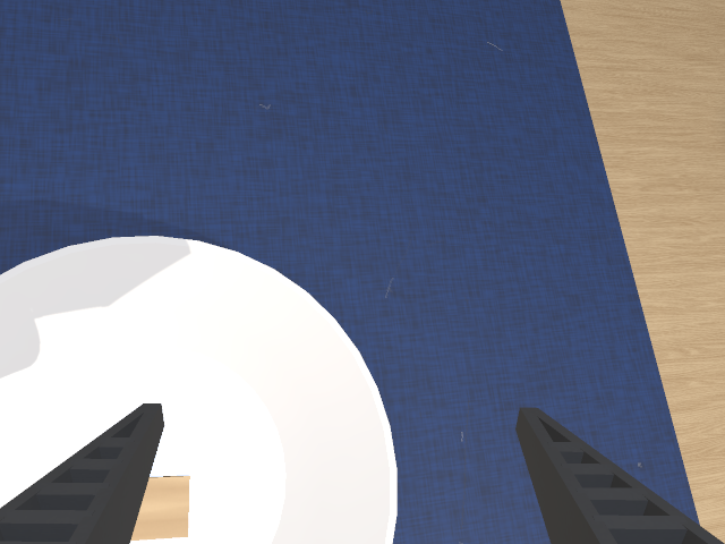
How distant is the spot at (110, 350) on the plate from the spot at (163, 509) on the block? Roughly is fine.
7 centimeters

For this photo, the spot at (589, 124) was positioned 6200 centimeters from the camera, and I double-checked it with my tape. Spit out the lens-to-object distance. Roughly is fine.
Roughly 35 centimeters. The 6200 centimeters figure must have the wrong number or unit.

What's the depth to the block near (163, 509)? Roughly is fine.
21 centimeters

